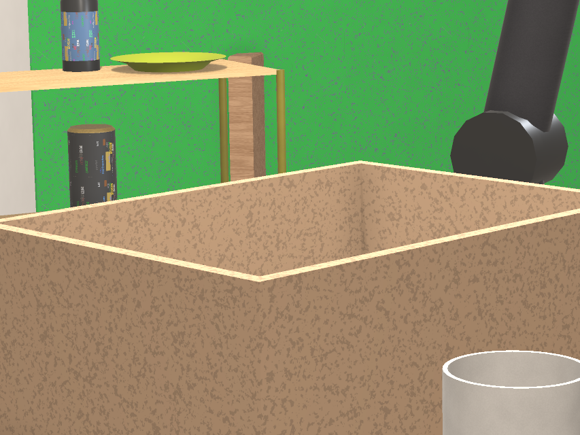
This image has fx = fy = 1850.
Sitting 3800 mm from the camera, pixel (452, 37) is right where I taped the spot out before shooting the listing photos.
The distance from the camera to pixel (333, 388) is 1020 mm.
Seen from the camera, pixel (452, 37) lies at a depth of 3800 mm.
